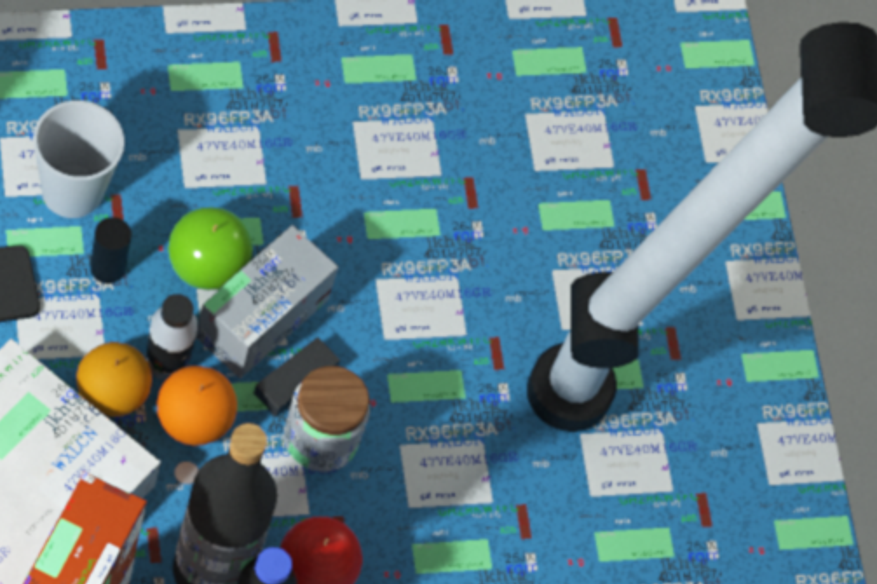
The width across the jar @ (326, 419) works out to 0.07 m.
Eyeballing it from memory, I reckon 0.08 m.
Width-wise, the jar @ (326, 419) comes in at 0.07 m.
